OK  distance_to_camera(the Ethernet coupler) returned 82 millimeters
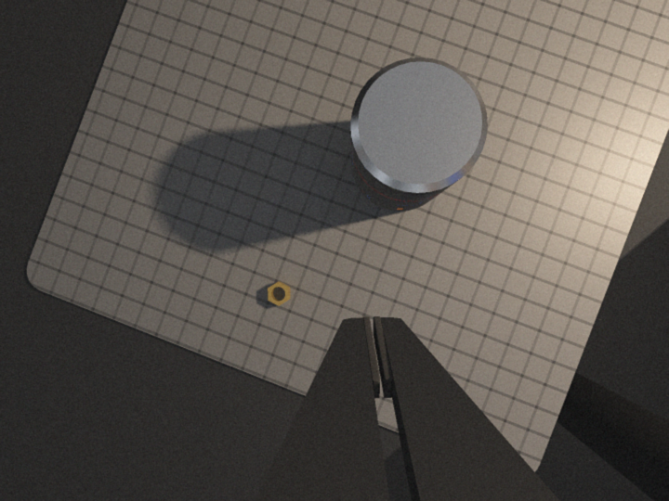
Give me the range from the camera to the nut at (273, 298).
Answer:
351 millimeters
